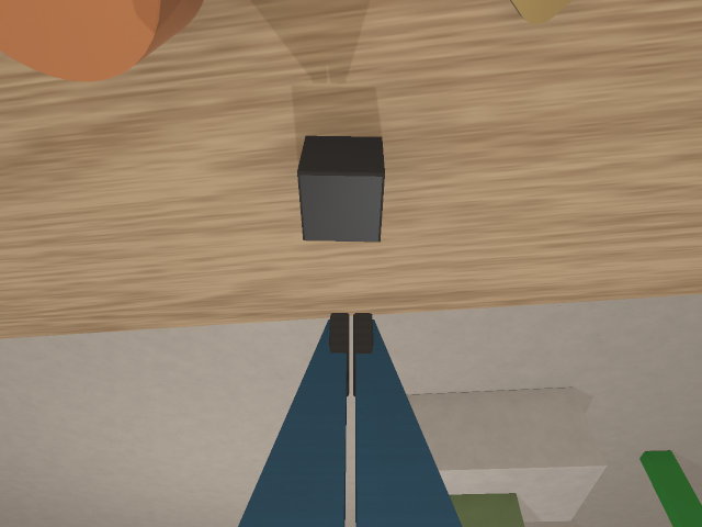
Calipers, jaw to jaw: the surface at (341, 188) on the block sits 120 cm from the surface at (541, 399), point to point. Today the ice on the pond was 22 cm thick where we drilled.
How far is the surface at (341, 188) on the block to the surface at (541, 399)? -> 120 cm.
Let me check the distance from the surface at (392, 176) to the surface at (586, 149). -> Roughly 5.3 cm.
